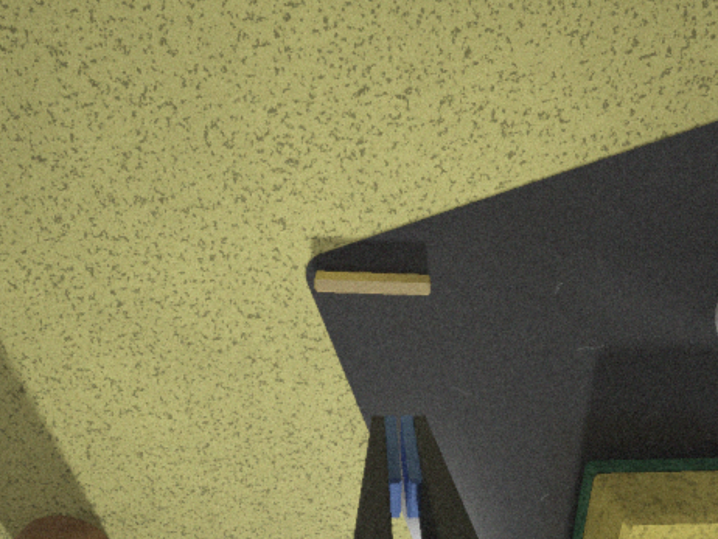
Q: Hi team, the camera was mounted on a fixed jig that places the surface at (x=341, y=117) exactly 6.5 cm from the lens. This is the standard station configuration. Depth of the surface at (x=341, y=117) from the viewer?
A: 6.5 cm
